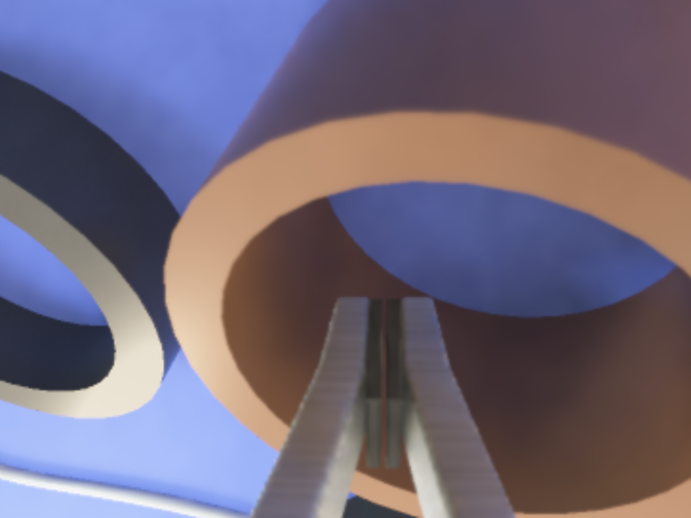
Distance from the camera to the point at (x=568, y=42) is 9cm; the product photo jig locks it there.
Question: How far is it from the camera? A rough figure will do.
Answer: 9cm

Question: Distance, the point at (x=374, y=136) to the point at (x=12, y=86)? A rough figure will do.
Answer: 11cm

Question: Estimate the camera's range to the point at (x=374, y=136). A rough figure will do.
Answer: 9cm

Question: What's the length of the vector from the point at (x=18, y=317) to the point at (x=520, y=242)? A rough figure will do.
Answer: 16cm

